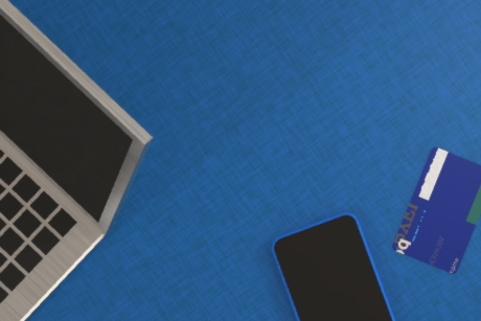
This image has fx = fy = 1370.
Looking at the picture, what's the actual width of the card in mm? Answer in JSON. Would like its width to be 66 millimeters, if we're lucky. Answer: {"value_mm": 53}
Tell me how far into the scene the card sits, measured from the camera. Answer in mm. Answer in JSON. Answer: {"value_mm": 1056}
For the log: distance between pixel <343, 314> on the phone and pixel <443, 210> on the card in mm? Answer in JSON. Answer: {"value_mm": 111}
